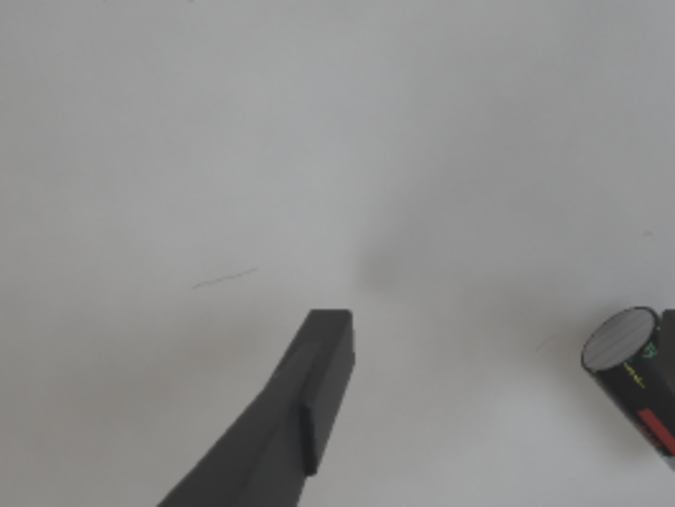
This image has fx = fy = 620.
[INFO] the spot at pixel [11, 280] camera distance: 21.1 cm
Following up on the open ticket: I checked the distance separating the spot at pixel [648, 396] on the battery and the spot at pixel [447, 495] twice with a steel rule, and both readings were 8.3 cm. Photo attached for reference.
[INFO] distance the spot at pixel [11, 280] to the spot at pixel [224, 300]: 6.5 cm
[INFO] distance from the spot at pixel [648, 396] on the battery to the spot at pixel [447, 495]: 8.3 cm
